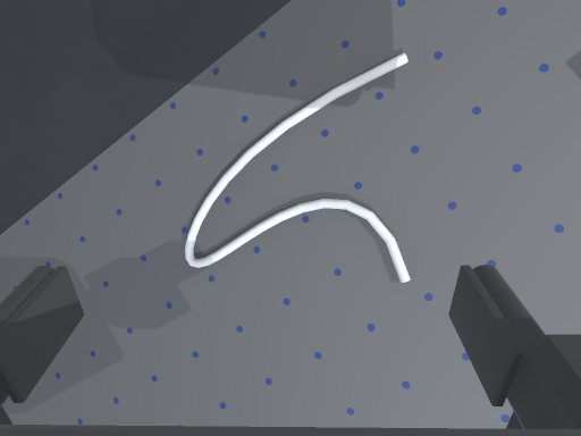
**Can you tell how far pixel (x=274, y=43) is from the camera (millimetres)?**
approximately 208 millimetres

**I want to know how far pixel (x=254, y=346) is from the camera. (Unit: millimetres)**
approximately 215 millimetres

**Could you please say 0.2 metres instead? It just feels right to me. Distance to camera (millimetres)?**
approximately 215 millimetres

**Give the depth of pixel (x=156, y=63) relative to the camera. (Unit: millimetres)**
approximately 229 millimetres

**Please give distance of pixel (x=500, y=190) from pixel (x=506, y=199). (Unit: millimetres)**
approximately 5 millimetres

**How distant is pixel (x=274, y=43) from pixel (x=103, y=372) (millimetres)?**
approximately 227 millimetres

